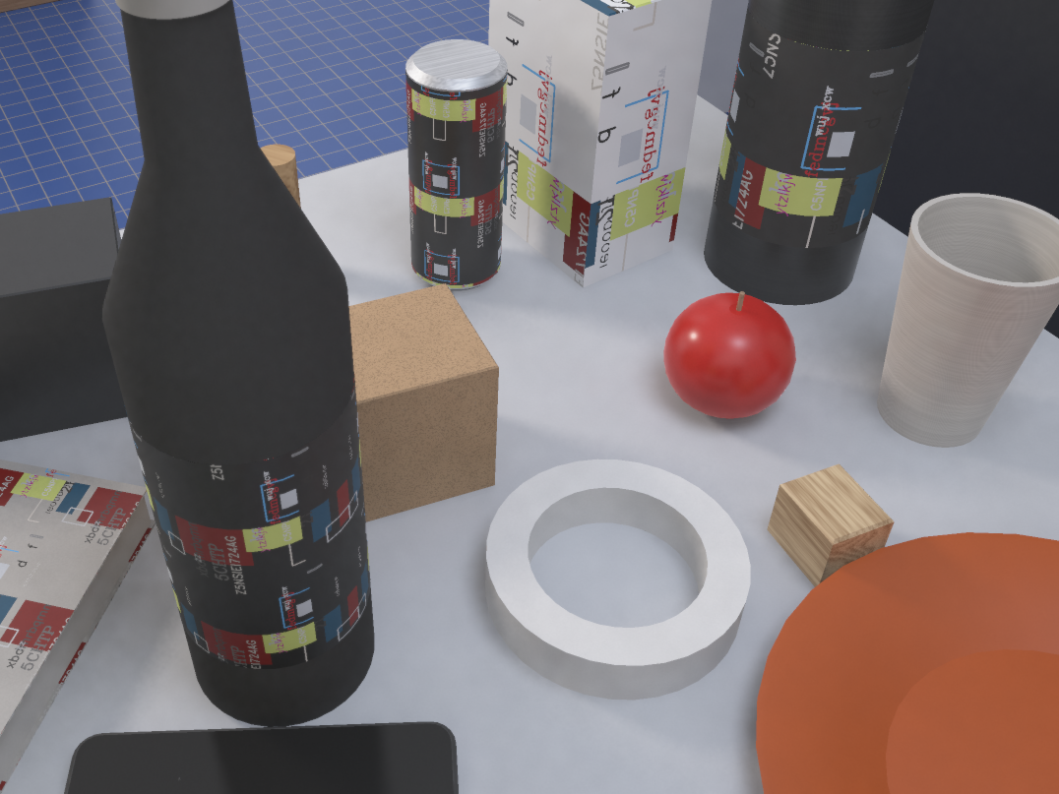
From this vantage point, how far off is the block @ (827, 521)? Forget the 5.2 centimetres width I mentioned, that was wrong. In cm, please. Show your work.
Physical size ≈ 4.4 cm
Edges: (786, 553), (863, 489)
Size in the image = √((863 − 786)² + (553 − 489)²) = 100 px
Focal length ≈ 1140 px
Depth = focal length × physical size / size in the image = 1140 × 4.4 / 100 = 50.2 cm
